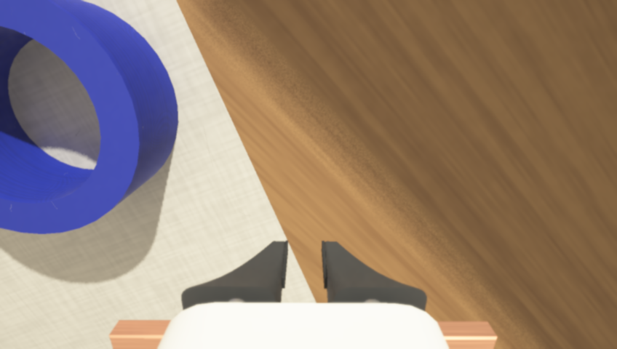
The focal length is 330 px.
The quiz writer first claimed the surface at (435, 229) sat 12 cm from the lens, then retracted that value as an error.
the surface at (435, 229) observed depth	21.5 cm
